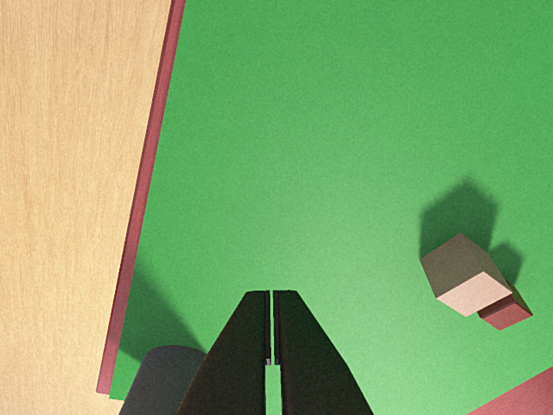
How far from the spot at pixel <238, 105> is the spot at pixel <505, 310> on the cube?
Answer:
0.218 m
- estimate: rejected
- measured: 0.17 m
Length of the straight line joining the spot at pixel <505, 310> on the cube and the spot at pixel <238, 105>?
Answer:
0.17 m
